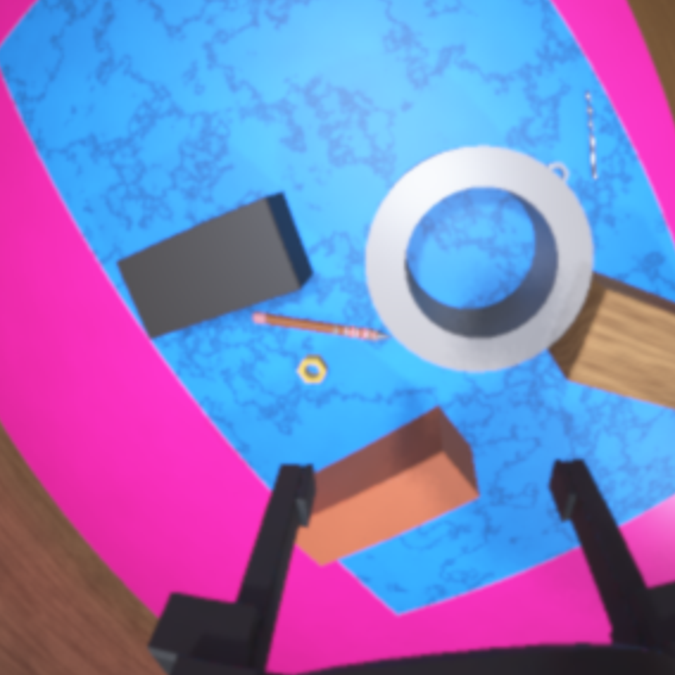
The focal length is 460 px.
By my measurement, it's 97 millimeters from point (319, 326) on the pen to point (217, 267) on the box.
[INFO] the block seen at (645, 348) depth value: 270 millimeters
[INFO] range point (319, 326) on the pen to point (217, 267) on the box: 97 millimeters
